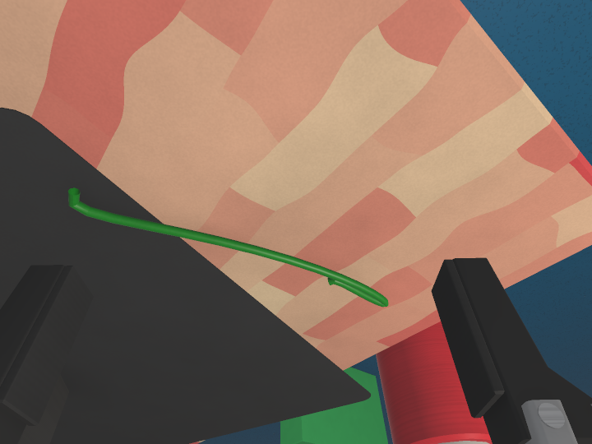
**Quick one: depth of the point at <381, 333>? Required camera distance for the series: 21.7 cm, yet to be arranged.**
21.4 cm

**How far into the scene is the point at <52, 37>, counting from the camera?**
9.8 cm

